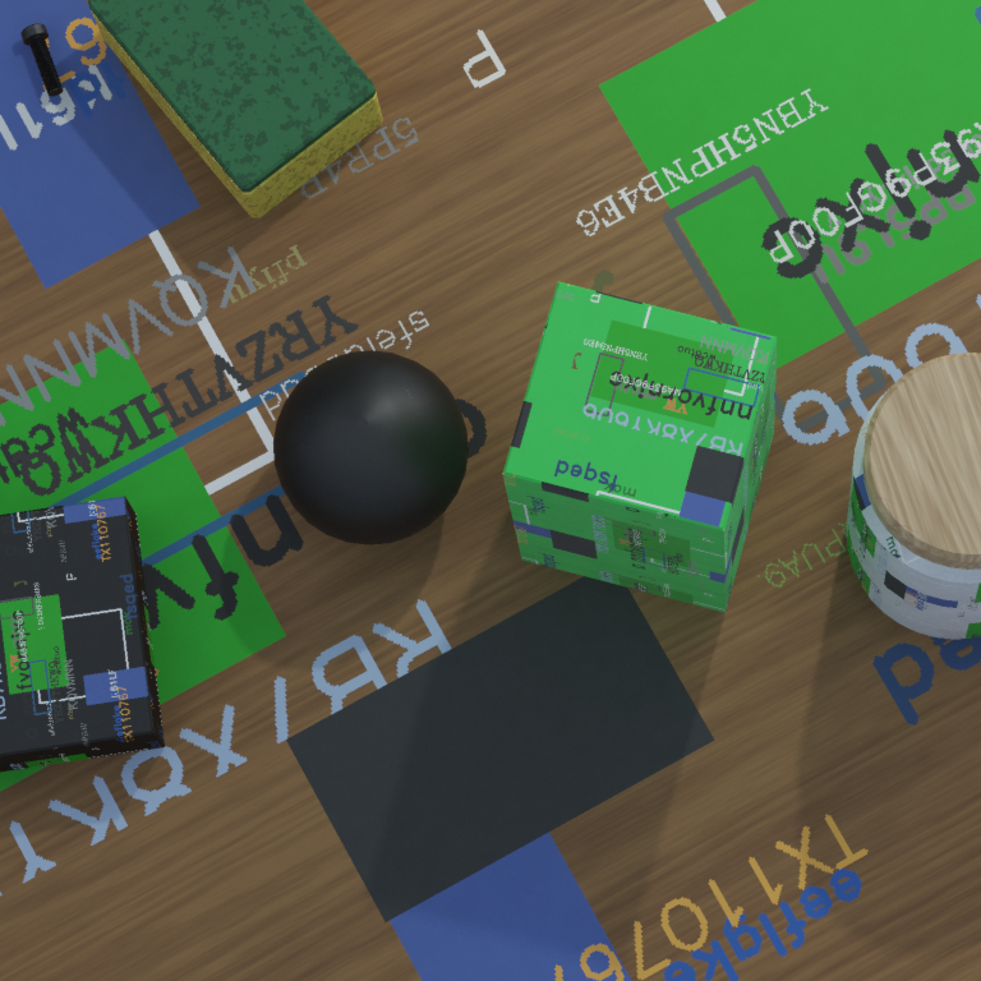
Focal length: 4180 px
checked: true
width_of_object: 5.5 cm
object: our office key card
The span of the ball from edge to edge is 7 cm.
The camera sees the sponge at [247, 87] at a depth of 146 cm.
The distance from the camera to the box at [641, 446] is 134 cm.
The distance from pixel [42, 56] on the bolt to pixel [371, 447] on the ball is 21 cm.
